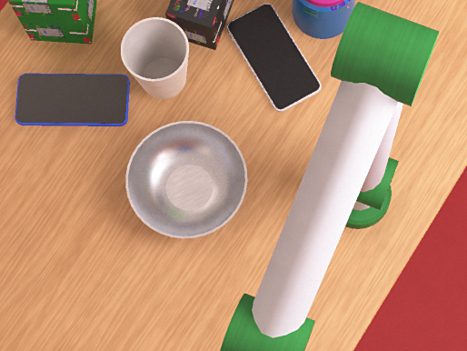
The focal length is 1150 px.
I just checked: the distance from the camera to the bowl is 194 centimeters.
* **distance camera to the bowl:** 194 centimeters
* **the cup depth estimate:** 199 centimeters
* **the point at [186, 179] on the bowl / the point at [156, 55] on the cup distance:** 23 centimeters
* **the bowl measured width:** 20 centimeters
